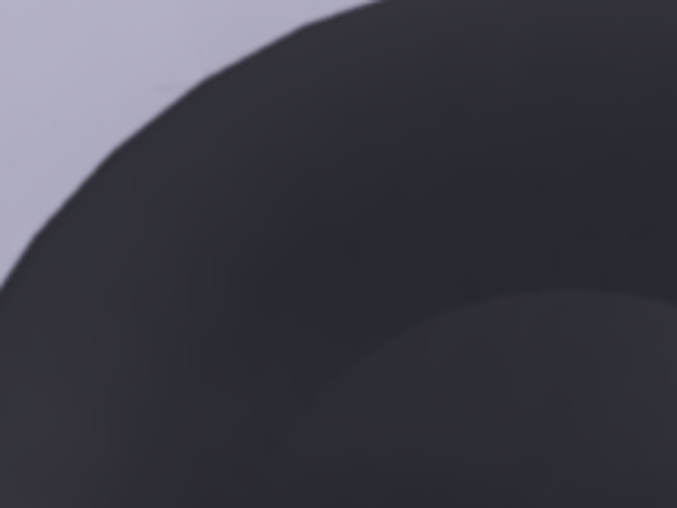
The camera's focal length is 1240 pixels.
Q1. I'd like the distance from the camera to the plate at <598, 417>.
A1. 17 cm

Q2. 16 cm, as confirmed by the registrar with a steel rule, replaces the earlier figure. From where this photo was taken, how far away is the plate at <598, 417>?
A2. 16 cm

